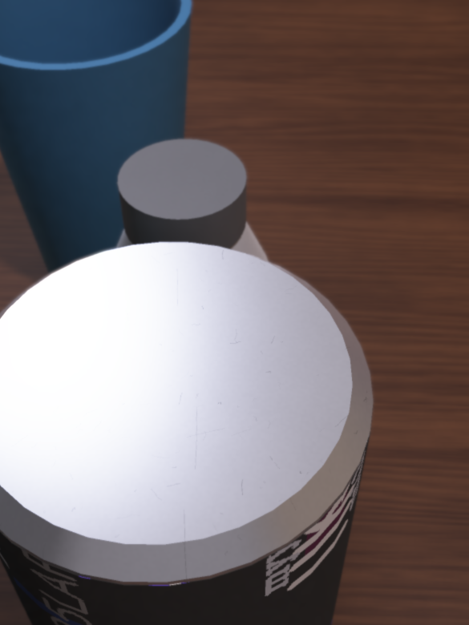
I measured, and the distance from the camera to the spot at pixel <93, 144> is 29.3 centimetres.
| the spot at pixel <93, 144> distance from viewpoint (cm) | 29.3 |
